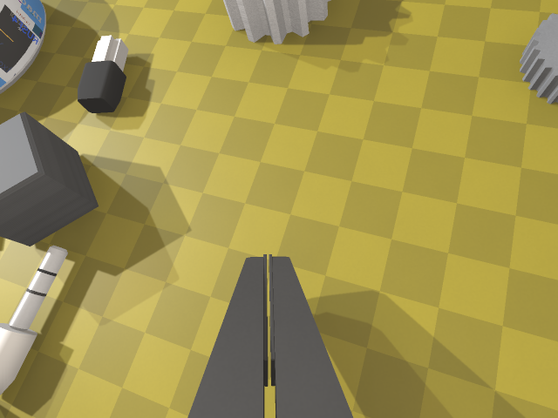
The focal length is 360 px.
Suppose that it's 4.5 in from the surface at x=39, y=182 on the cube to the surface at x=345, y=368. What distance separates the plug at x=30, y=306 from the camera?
4.9 in
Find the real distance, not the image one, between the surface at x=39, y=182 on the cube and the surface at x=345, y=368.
4.5 in
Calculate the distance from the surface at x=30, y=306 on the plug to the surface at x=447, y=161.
6 in
